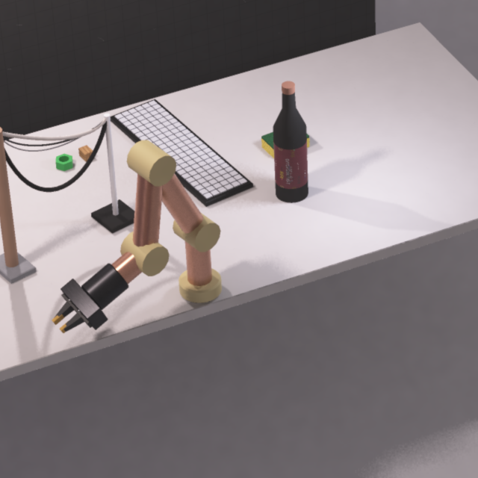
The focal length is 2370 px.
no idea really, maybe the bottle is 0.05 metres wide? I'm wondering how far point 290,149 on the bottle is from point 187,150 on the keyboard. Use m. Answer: Estimated: 0.35 metres.
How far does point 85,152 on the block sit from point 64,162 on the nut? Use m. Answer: It comes to 0.06 metres.
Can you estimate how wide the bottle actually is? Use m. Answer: My estimate is 0.07 metres.
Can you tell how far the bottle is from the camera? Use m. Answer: The depth is 5.36 metres.
